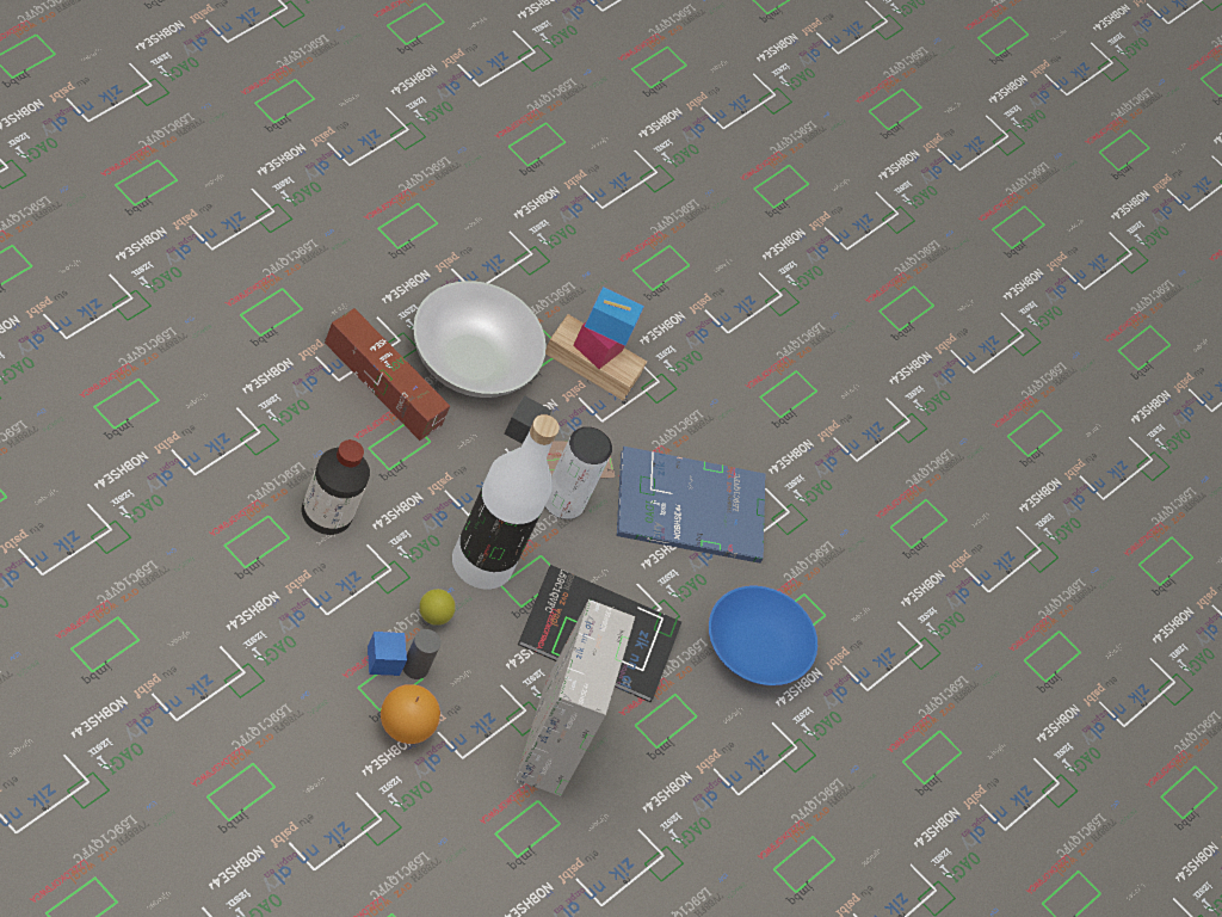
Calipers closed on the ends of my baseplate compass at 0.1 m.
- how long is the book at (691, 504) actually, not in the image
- 0.18 m
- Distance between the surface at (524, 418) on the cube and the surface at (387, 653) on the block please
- 0.39 m
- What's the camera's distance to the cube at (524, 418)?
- 4.41 m
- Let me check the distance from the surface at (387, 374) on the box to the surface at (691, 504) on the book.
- 0.41 m
